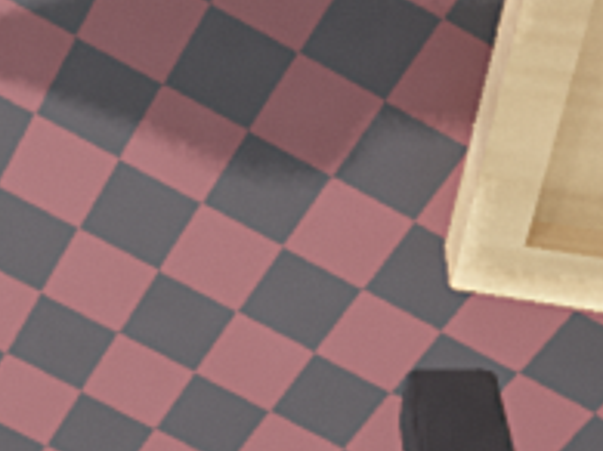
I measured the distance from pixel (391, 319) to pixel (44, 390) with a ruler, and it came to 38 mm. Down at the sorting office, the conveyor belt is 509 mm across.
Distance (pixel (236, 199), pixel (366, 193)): 12 mm
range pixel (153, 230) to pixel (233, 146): 12 mm
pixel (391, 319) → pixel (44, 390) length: 38 mm
